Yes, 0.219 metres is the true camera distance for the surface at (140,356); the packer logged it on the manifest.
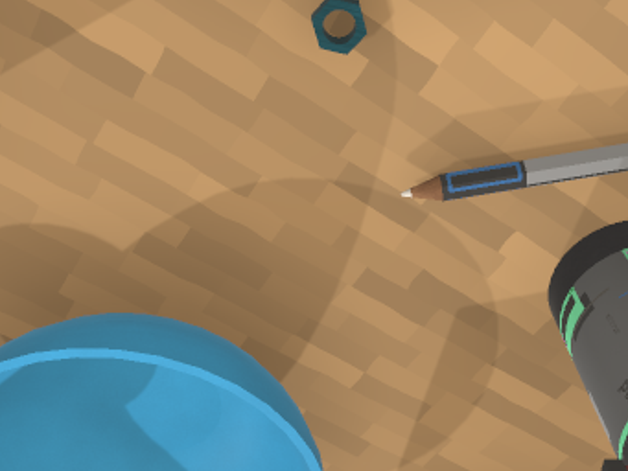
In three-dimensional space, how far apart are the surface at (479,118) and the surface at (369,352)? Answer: approximately 0.104 metres
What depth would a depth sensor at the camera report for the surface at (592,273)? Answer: approximately 0.25 metres
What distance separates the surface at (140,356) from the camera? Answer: 0.219 metres
